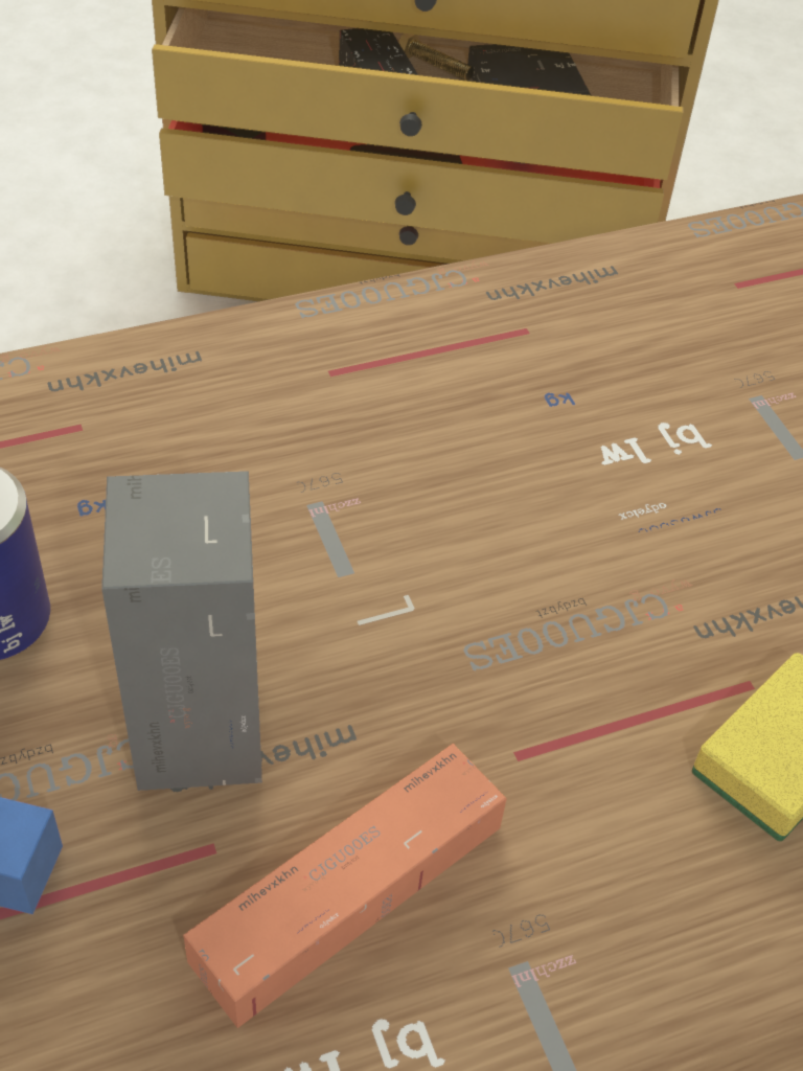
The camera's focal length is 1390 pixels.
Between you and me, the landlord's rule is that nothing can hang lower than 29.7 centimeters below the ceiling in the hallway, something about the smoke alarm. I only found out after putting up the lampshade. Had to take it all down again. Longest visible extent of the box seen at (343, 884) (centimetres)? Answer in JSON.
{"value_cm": 18.8}
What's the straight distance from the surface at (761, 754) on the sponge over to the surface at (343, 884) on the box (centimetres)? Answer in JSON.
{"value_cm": 25.8}
